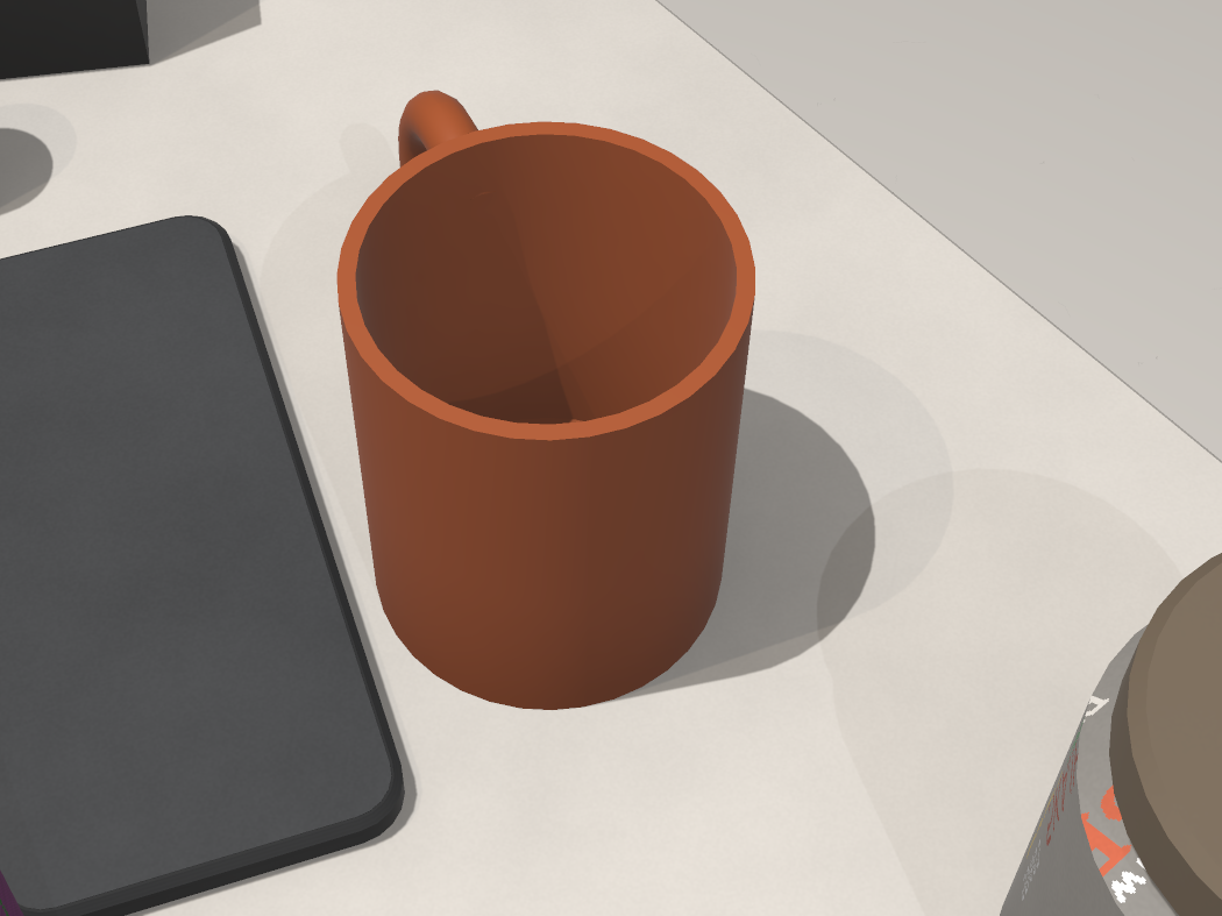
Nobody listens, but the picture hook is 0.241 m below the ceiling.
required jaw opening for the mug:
0.064 m.
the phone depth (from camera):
0.39 m.
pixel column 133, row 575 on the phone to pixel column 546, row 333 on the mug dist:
0.09 m.
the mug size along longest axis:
0.106 m.
